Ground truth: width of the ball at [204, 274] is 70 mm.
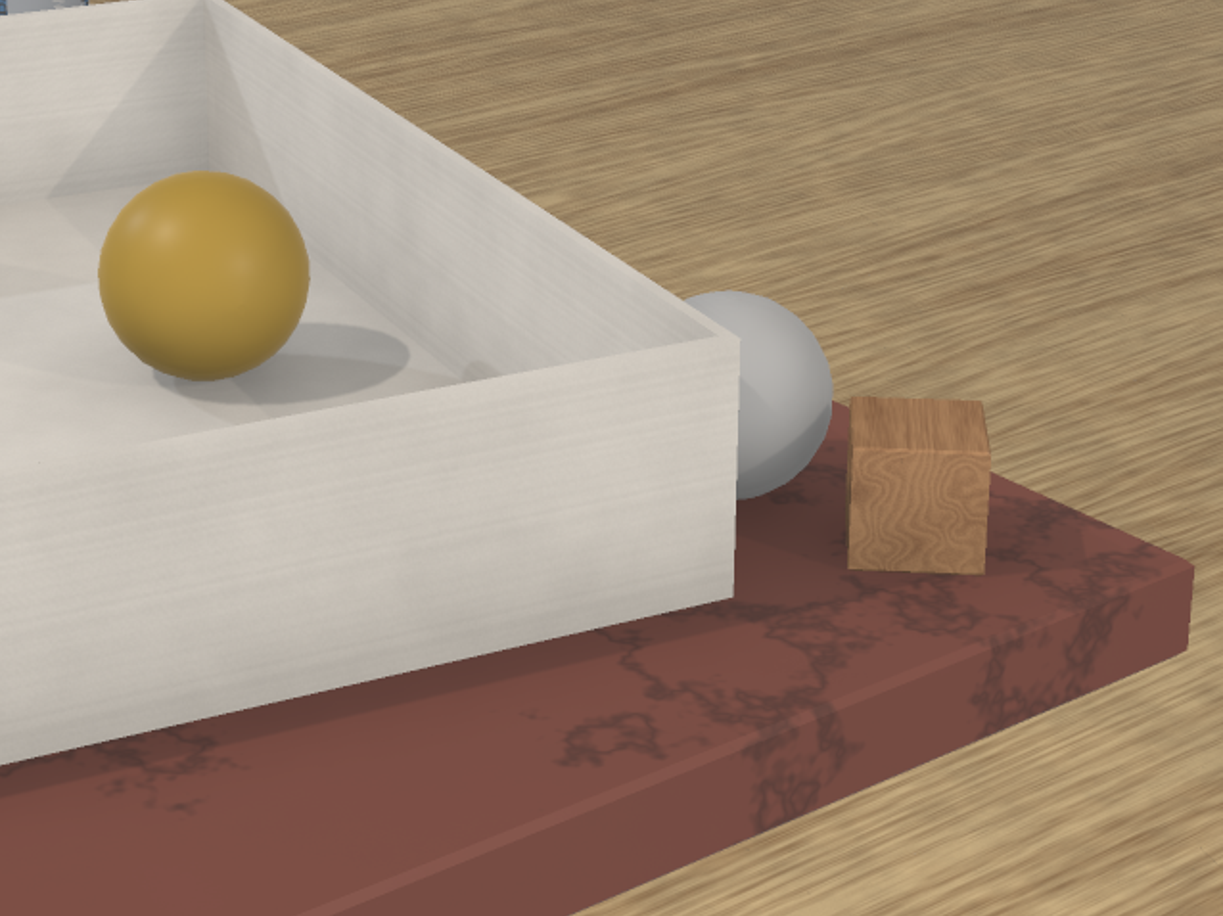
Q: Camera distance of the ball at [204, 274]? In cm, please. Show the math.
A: Physical size = 7.0 cm, as given
Opposite edges: (98, 275), (309, 275)
Size in the image = 309 - 98 = 211 px
Focal length ≈ 2830 px
Distance = focal length · physical size / size in the image = 2830 · 7.0 / 211 = 93.9 cm
